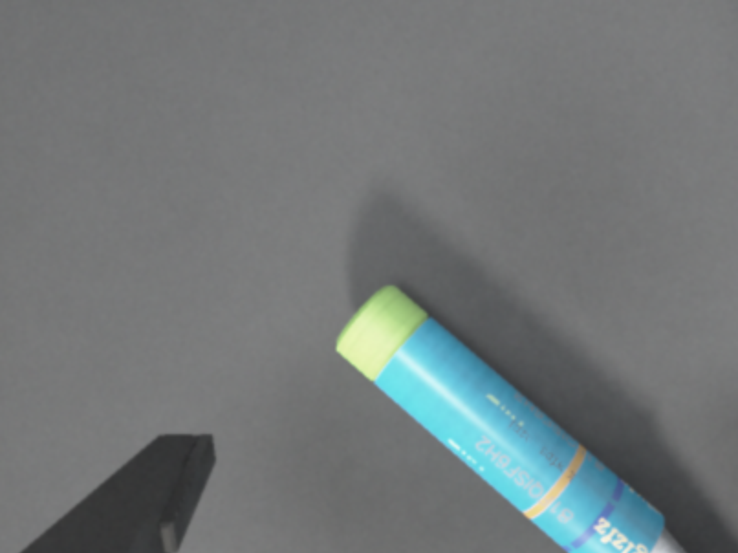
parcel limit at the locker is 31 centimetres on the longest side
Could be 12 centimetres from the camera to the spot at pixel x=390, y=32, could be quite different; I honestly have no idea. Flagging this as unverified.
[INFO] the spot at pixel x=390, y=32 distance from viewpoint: 16 centimetres
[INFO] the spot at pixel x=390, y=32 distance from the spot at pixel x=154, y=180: 6 centimetres
